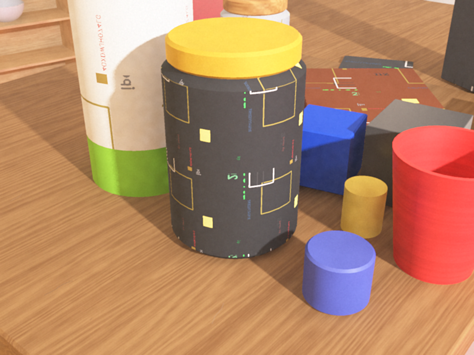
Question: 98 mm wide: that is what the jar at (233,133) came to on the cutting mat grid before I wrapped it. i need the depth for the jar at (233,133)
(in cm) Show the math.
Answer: Physical span ~ 9.8 cm (given)
Edges: (165, 138), (302, 138)
Apparent span = 302 - 165 = 137 px
Focal length ~ 570 px
Depth = focal length * physical span / apparent span = 570 * 9.8 / 137 = 40.8 cm
